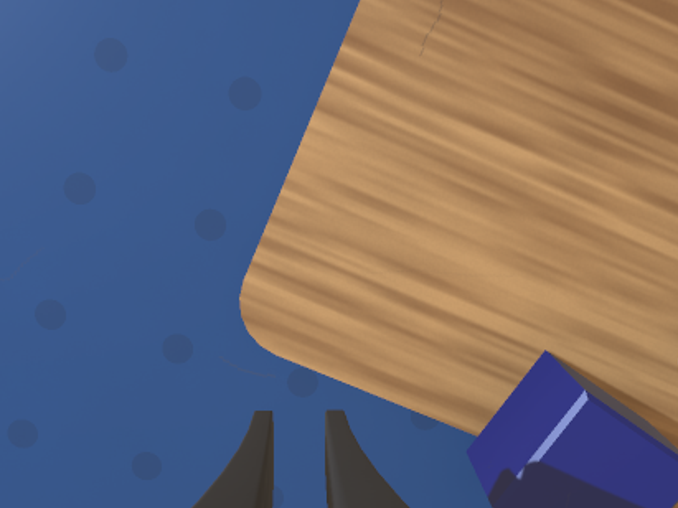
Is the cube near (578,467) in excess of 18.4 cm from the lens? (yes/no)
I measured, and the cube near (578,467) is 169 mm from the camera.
No
